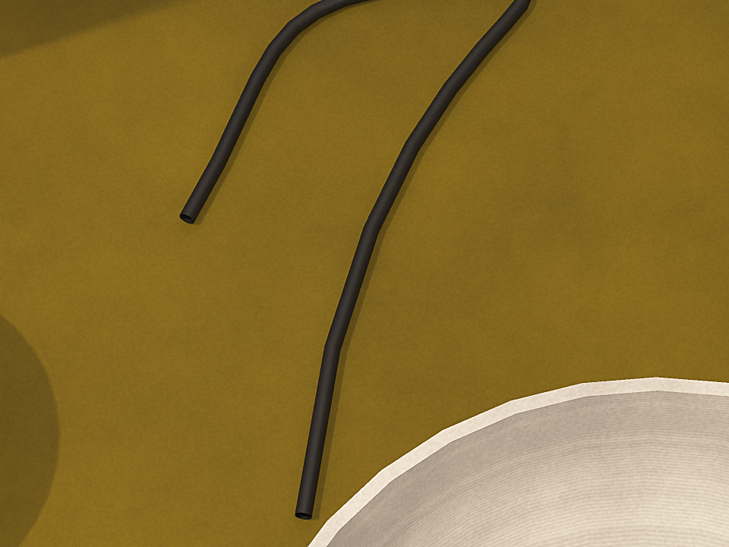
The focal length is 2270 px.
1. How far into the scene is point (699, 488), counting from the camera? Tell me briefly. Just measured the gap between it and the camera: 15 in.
Relative to the camera, point (699, 488) sits at a depth of 15 in.
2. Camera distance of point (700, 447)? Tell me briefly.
The z-distance from the camera to point (700, 447) is 14.8 in.
